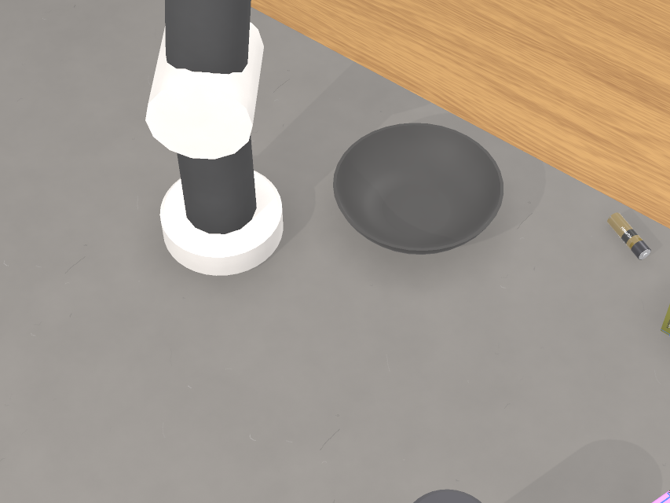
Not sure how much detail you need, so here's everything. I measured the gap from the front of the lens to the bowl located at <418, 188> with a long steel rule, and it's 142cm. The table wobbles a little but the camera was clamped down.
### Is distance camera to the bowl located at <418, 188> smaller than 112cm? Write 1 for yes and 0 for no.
0

